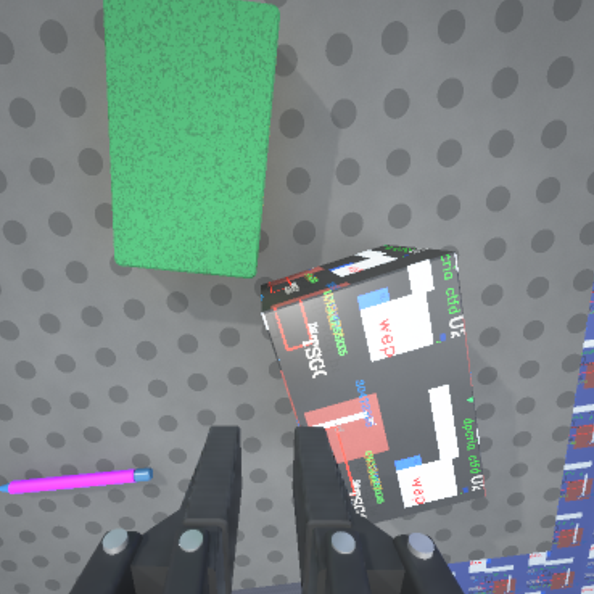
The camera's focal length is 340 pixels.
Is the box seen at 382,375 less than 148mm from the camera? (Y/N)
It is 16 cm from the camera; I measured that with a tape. N
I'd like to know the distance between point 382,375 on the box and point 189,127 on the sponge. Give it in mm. ~157mm
